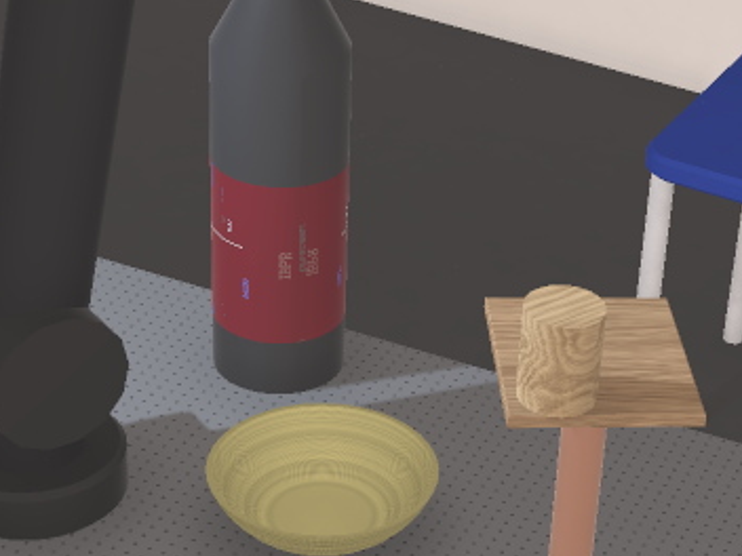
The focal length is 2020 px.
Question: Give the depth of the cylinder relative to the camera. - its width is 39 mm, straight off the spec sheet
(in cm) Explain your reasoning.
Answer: True span ≈ 3.9 cm (given)
Edge pixels: (521, 347), (599, 354)
Span in pixels = √((599 - 521)² + (354 - 347)²) = 78 px
Distance from the camera = focal length · true span / span in pixels = 2020 · 3.9 / 78 = 101.0 cm
